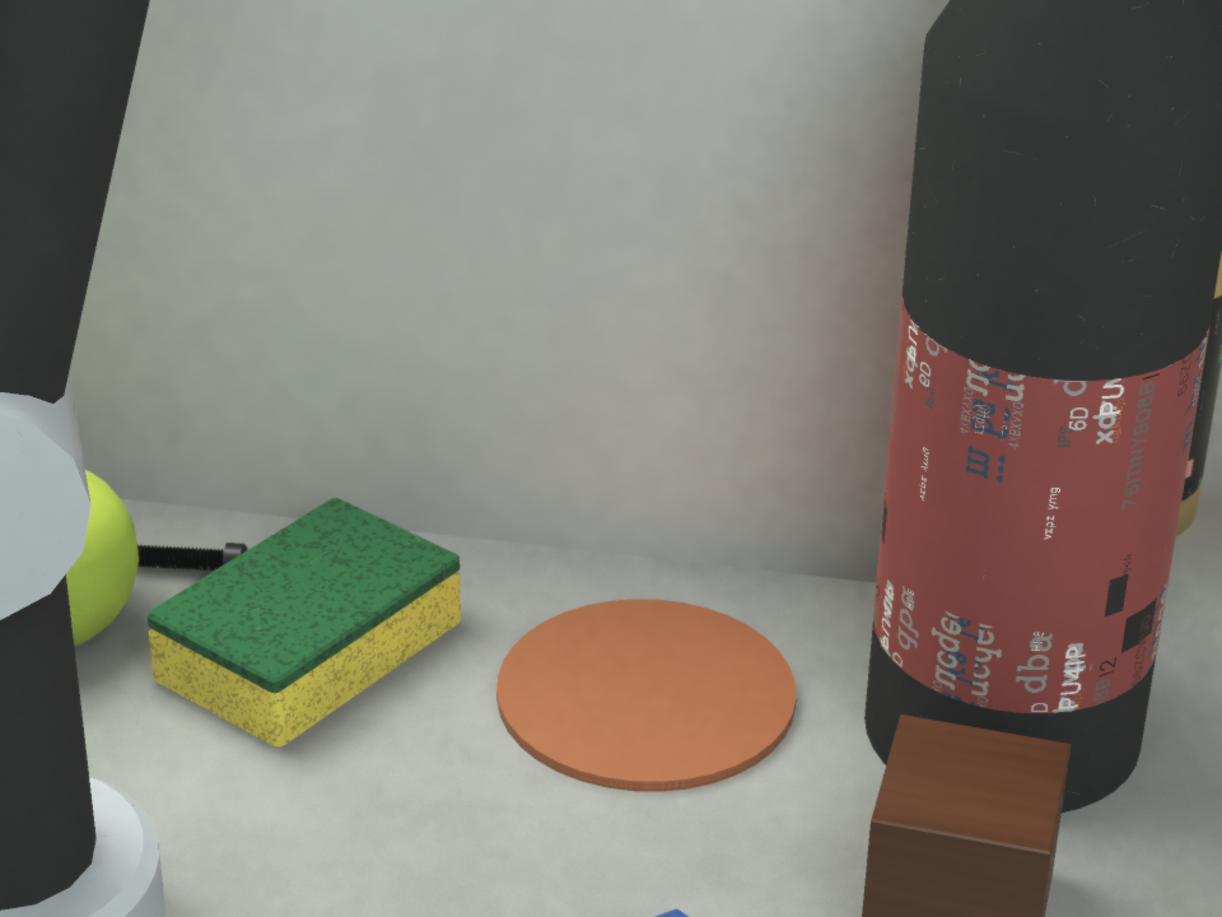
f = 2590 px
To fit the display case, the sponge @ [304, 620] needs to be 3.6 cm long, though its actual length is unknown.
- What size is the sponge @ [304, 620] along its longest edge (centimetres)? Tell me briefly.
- 9.6 cm.
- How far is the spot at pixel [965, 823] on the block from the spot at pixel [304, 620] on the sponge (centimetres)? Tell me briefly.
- roughly 23 cm
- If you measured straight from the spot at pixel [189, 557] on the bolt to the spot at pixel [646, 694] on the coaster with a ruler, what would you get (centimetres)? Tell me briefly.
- roughly 17 cm
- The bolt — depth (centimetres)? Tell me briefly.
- Estimated at 88.8 cm.
